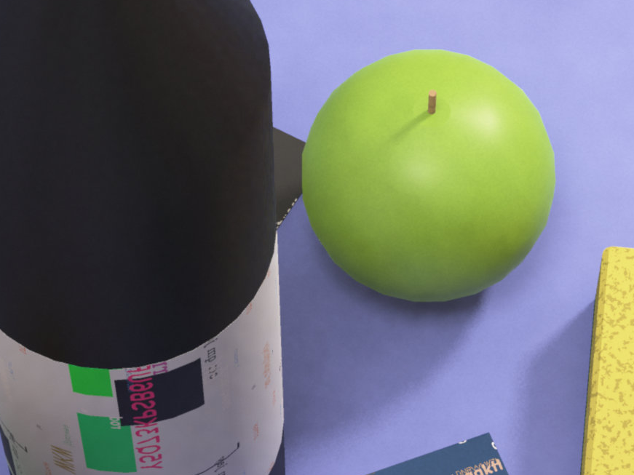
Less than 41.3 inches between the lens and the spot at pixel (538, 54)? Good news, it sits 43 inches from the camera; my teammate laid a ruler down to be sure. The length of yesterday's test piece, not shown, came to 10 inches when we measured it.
no
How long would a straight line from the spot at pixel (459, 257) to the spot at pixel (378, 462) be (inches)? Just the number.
3.3
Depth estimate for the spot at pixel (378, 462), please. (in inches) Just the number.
39.3
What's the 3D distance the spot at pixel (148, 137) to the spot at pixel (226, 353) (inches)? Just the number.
4.9
